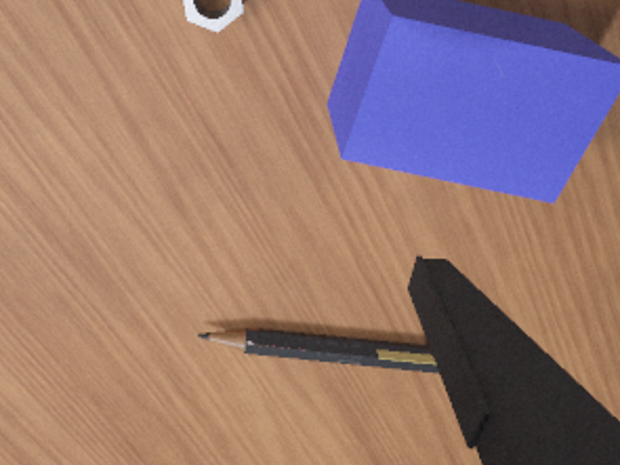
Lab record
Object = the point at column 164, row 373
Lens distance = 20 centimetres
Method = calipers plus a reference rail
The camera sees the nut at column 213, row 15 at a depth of 12.7 centimetres.
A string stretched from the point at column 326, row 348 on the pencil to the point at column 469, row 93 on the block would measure 9.6 centimetres.
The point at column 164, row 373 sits 20 centimetres from the camera.
